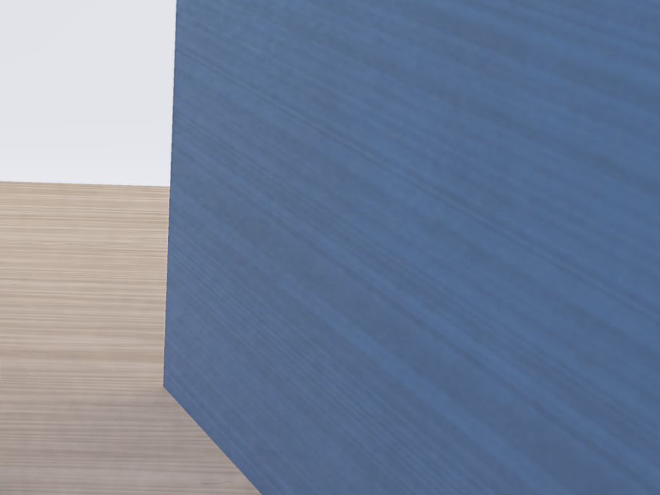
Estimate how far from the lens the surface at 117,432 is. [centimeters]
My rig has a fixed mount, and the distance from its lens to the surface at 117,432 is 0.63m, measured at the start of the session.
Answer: 63 cm
